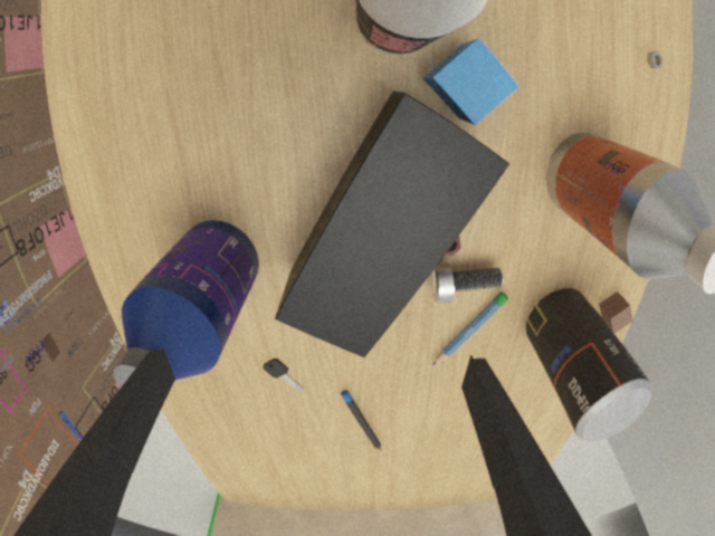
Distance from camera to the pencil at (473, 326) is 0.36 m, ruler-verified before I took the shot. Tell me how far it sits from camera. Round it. It's 0.36 m.
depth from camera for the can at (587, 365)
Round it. That's 0.26 m.
